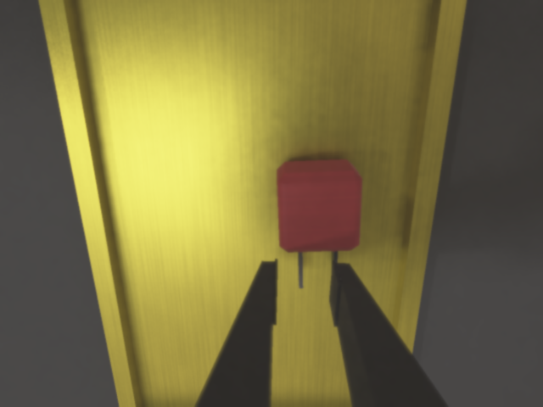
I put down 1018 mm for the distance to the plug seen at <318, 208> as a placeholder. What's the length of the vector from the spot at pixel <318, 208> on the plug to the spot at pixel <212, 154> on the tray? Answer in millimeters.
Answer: approx. 44 mm
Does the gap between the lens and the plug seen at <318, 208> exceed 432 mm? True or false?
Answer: false
